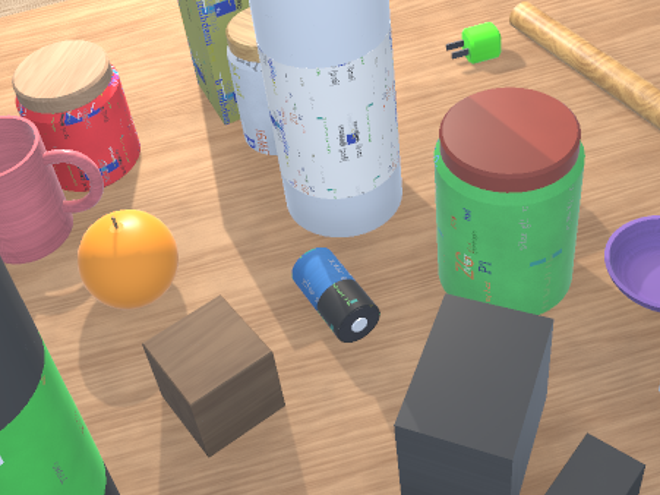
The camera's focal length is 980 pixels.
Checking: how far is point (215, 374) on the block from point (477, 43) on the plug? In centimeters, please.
39.1 cm
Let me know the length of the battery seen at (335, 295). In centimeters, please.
6.7 cm
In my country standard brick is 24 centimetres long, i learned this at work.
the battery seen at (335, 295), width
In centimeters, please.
3.1 cm
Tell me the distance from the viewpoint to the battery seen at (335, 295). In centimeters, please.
63.3 cm
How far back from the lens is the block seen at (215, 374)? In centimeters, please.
57.1 cm
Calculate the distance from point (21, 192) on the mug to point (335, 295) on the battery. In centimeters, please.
23.9 cm
